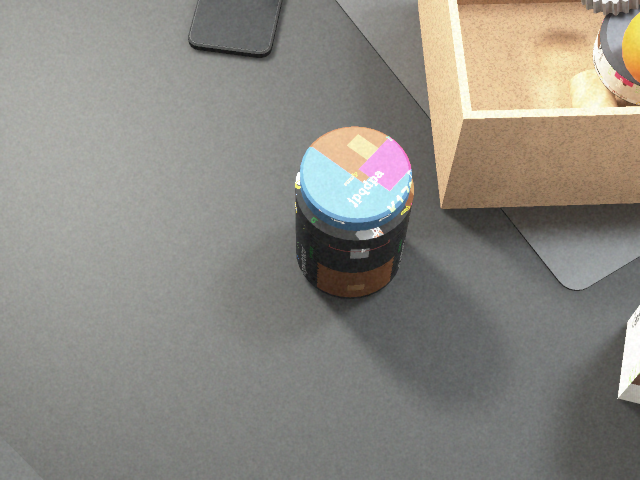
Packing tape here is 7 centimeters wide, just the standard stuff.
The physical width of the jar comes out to 7.5 centimeters.
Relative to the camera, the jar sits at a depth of 62.7 centimeters.
